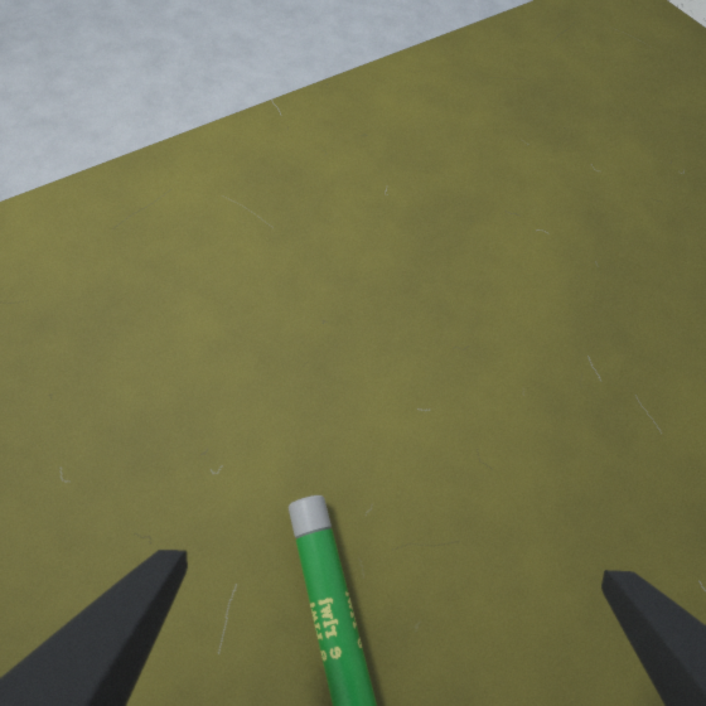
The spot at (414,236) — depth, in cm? About 28.8 cm from the camera.
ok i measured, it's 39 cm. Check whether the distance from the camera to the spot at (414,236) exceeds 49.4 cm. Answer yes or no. no
